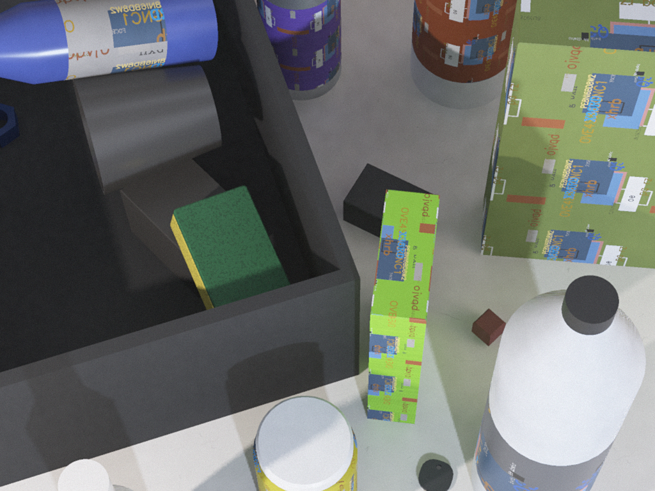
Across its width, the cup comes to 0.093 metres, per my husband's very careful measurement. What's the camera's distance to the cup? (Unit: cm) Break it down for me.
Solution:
Physical span ~ 9.3 cm (as stated)
Edges: (87, 137), (213, 102)
Span in pixels = sqrt((213 - 87)**2 + (137 - 102)**2) = 131 px
Focal length ~ 1430 px
Depth = focal length * physical span / span in pixels = 1430 * 9.3 / 131 = 101.5 cm
